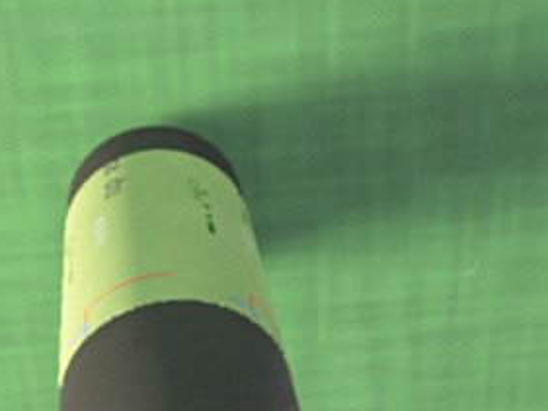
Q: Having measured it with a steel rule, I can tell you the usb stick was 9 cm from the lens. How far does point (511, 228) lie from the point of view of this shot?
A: approx. 30 cm
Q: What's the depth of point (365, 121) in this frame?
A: approx. 28 cm
